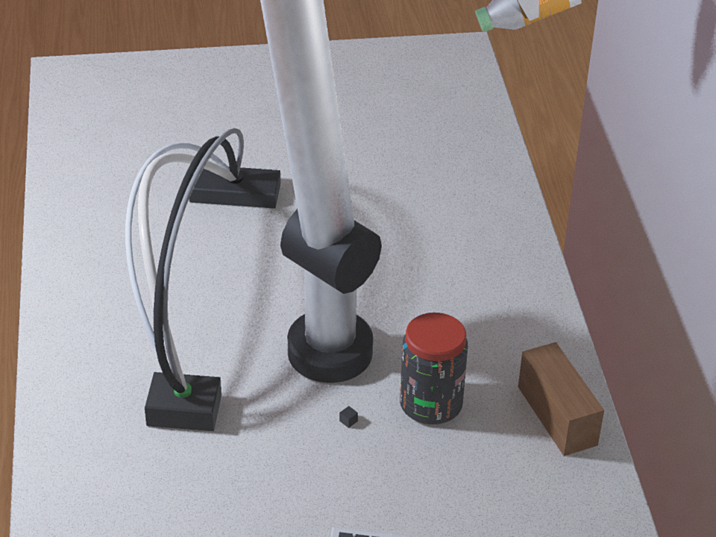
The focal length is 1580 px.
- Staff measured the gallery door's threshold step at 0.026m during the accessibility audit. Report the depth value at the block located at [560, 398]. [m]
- It's about 1.93 meters away.
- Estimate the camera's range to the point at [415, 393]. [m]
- The camera is 1.95 meters from the point at [415, 393].
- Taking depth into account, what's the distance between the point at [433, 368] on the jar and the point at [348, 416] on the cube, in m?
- 0.13 meters
